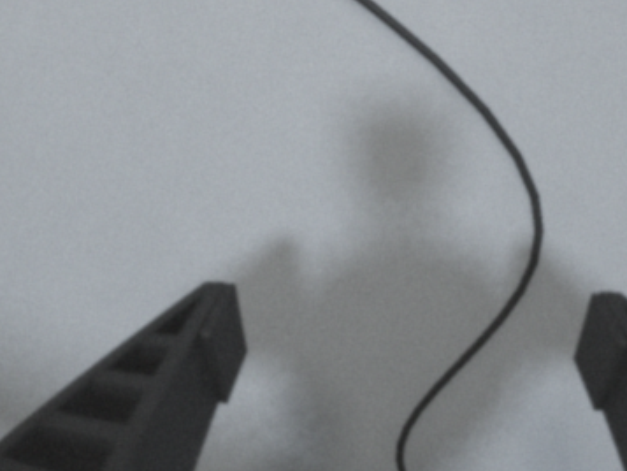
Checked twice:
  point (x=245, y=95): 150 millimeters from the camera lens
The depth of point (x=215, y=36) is 146 millimeters.
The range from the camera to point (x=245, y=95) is 150 millimeters.
